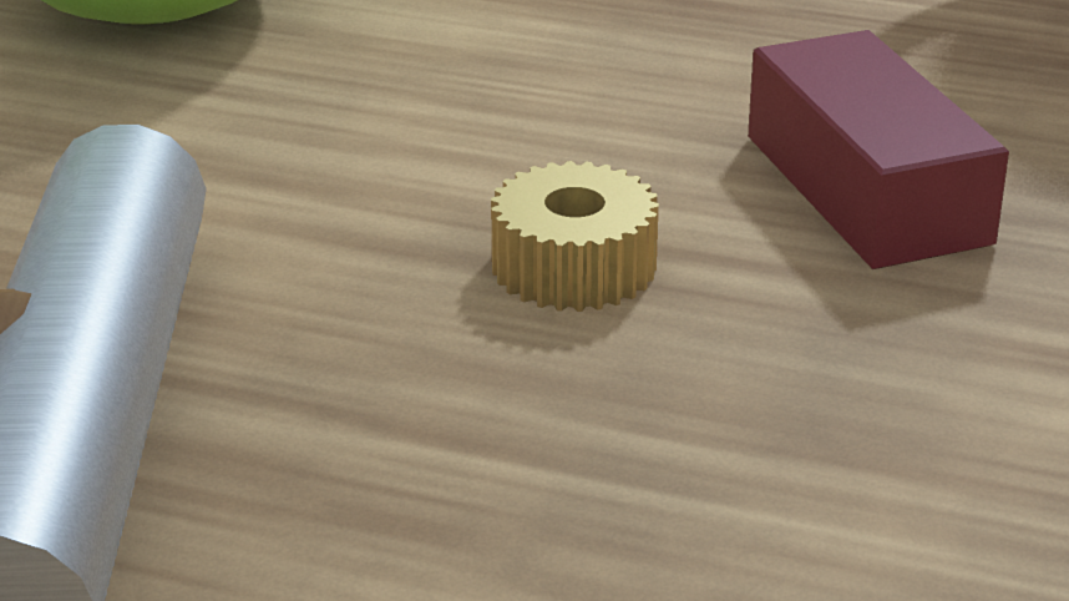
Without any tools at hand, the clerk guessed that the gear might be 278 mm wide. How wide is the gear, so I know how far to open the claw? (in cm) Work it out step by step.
Depth ≈ 34.5 cm
Endpoints: (491, 236), (657, 236)
Size in the image = 657 - 491 = 166 px
Focal length ≈ 1970 px
Physical size = depth · size in the image / focal length = 34.5 · 166 / 1970 = 2.9 cm
